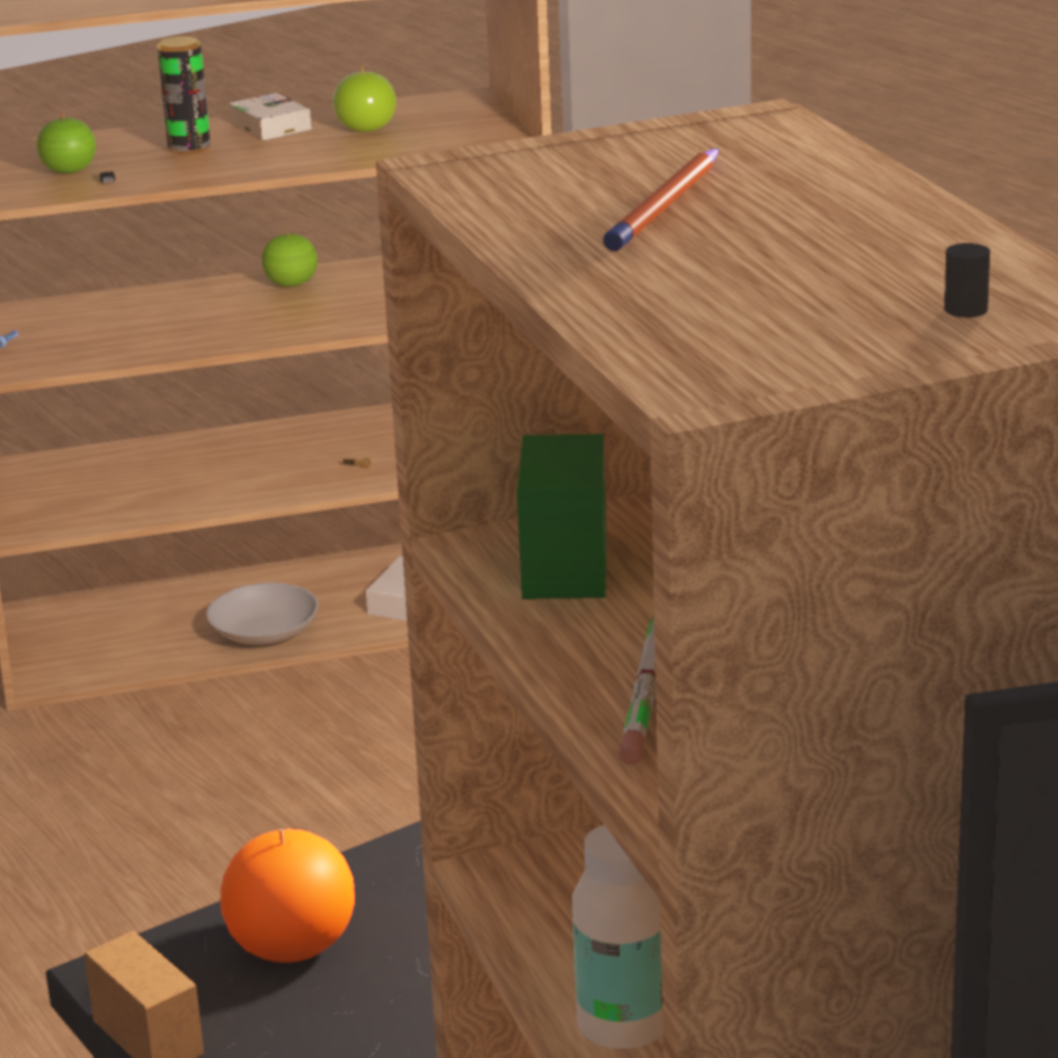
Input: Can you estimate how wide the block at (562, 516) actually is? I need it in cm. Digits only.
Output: 3.9
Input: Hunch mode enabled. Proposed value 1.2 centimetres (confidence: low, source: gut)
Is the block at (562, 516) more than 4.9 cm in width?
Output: No.
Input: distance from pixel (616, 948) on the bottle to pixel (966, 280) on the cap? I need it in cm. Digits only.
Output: 35.8
